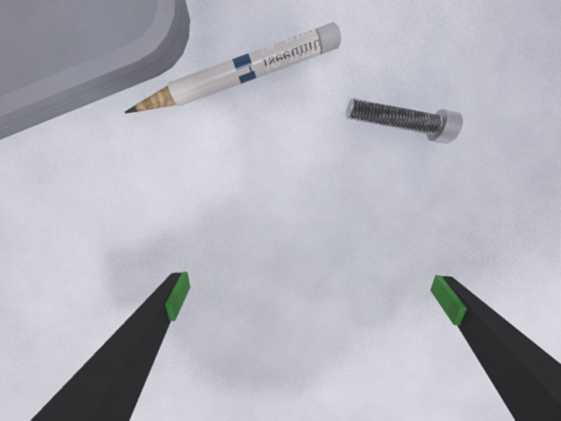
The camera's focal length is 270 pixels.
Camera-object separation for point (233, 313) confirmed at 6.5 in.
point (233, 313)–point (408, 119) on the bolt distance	5.8 in
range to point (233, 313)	6.5 in
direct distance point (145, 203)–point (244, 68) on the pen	3.6 in
